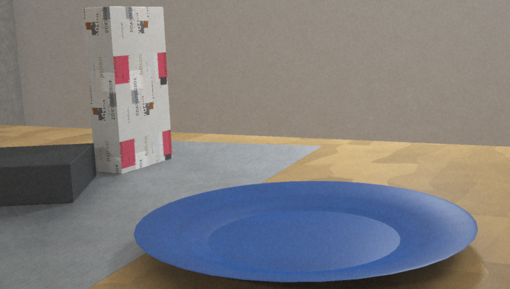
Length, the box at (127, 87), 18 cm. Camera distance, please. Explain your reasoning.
Real span ≈ 18.0 cm (from the question)
Edges: (122, 6), (133, 170)
Apparent span = √((133 - 122)² + (170 - 6)²) = 164 px
Focal length ≈ 660 px
Distance from the camera = focal length · real span / apparent span = 660 · 18.0 / 164 = 72.4 cm
